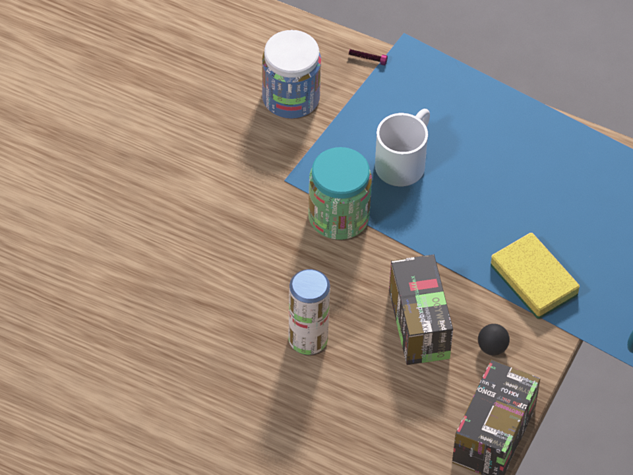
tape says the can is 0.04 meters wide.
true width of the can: 0.04 meters
